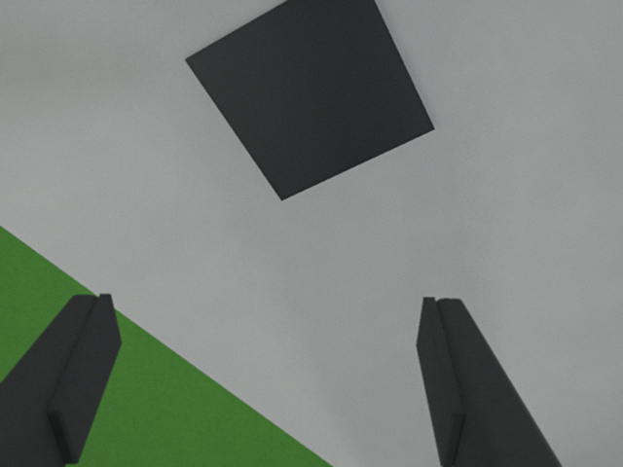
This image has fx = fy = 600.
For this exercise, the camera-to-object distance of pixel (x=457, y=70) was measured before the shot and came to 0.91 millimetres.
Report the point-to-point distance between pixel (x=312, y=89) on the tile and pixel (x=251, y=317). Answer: 142 millimetres
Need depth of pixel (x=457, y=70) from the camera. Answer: Roughly 257 millimetres. The 0.91 millimetres figure must have the wrong number or unit.
